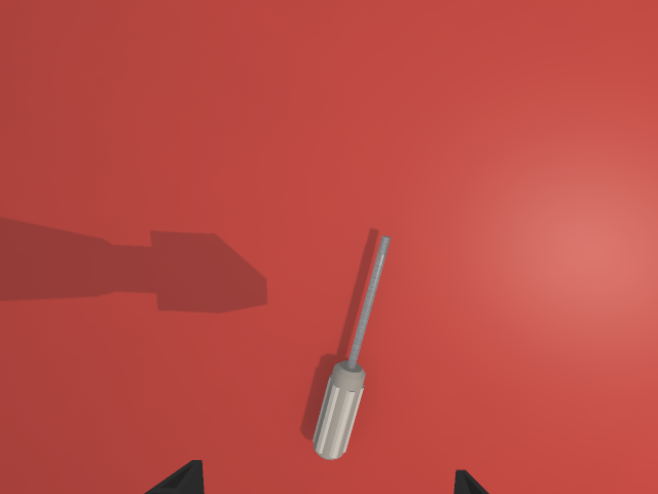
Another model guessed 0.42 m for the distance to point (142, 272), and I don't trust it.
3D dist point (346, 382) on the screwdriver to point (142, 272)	0.139 m
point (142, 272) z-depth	0.271 m
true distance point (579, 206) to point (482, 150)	0.064 m
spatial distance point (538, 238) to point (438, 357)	0.092 m
